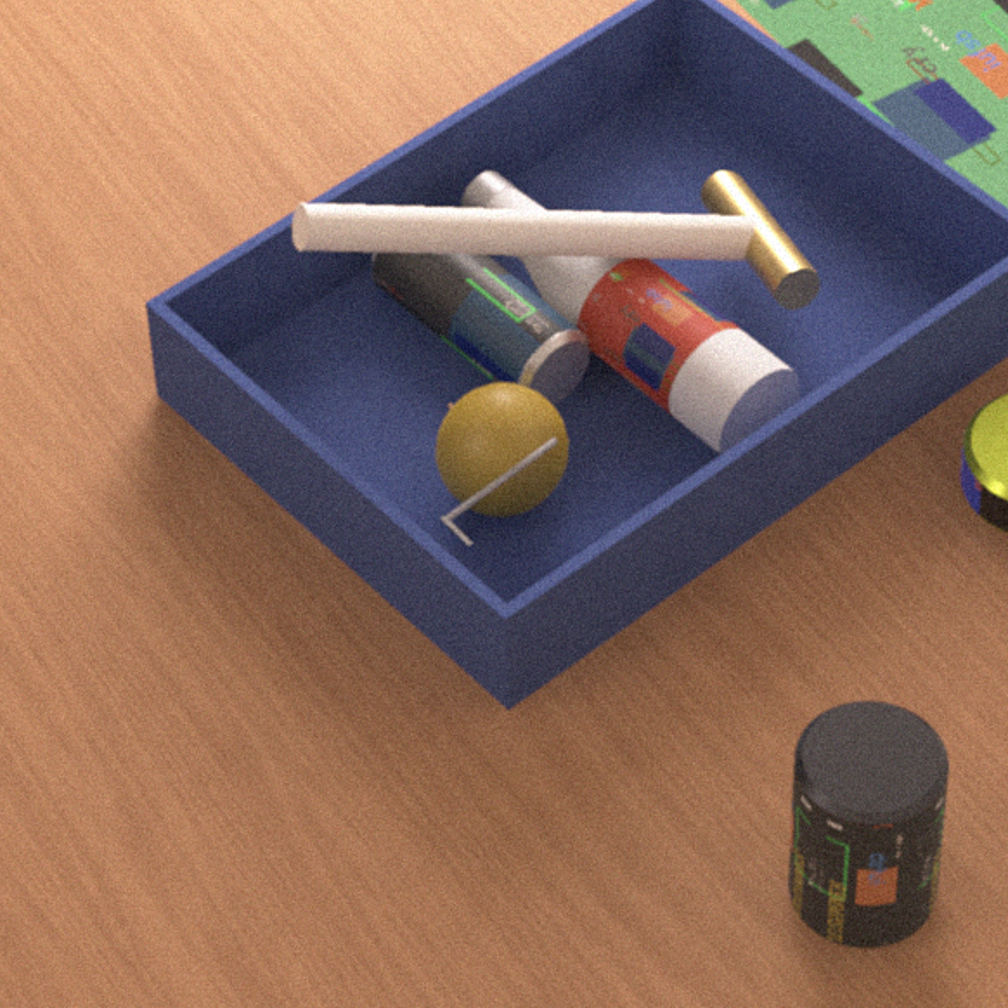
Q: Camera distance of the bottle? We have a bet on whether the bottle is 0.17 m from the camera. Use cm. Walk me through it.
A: Actual span ~ 15.0 cm
Edges: (562, 257), (768, 421)
Span in the image = sqrt((768 - 562)**2 + (421 - 257)**2) = 263 px
Focal length ~ 3980 px
Depth = focal length * actual span / span in the image = 3980 * 15.0 / 263 = 227.0 cm
